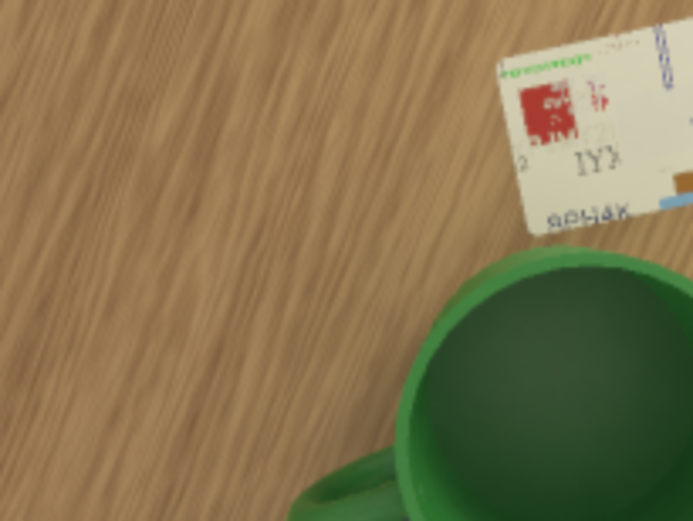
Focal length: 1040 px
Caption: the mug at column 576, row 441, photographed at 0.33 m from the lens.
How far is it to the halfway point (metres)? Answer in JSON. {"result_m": 0.165}
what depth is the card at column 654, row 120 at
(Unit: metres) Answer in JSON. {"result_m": 0.327}
